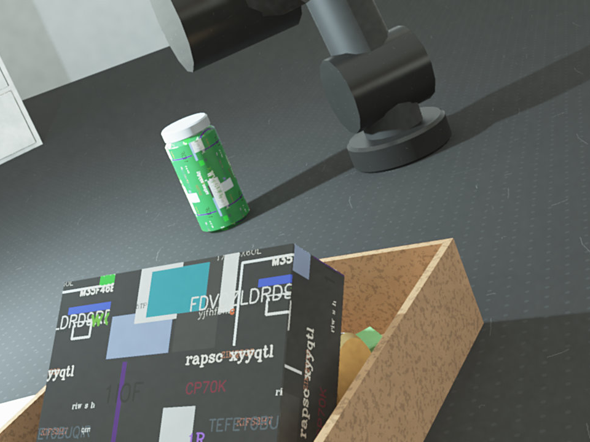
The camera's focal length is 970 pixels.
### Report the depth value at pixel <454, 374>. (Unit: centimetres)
I'd estimate 69 cm.

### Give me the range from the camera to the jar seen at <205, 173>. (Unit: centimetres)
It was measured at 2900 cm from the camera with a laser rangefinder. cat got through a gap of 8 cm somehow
Roughly 119 cm. The 2900 cm figure must have the wrong number or unit.

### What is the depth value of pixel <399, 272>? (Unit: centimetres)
Approximately 75 cm.

